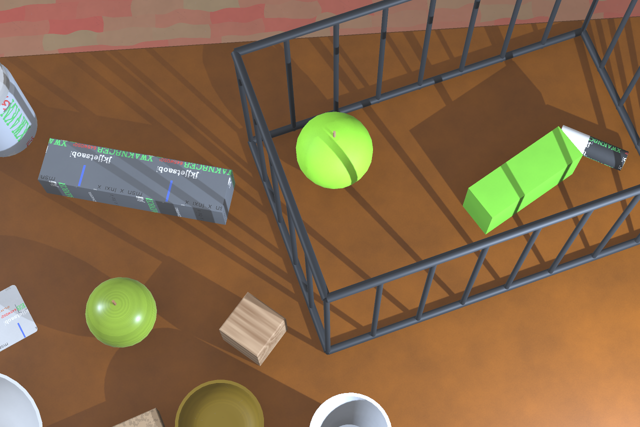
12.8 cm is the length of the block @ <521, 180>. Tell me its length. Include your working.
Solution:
Actual size = 12.8 cm (from the question)
There's nothing to calculate: the length is 12.8 cm.
